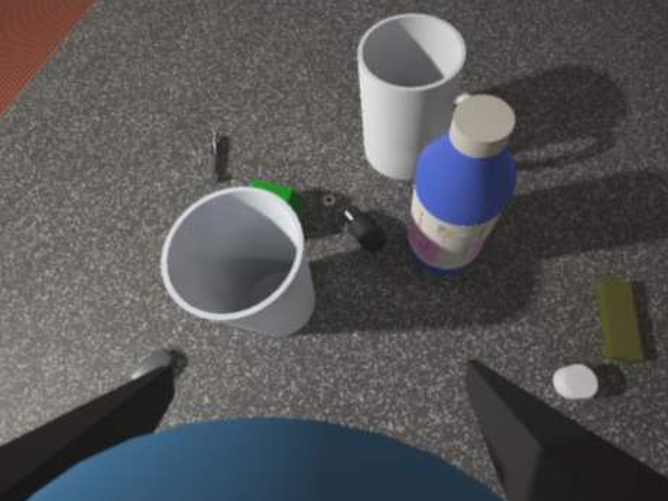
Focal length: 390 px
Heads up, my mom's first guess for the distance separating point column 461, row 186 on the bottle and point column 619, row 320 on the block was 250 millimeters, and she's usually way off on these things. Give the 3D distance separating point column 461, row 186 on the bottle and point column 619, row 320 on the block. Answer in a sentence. That's roughly 179 millimeters.
